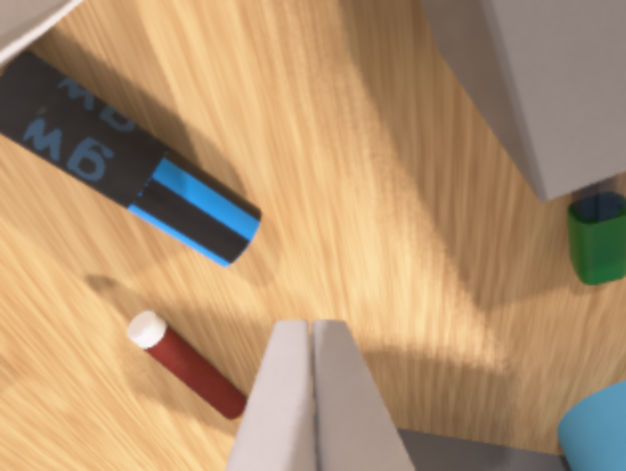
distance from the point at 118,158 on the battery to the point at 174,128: 21 mm.
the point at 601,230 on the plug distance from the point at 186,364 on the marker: 149 mm.
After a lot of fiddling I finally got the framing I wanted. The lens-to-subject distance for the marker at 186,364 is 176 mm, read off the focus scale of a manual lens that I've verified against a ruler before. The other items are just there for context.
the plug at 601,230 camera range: 133 mm.
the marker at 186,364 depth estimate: 176 mm.
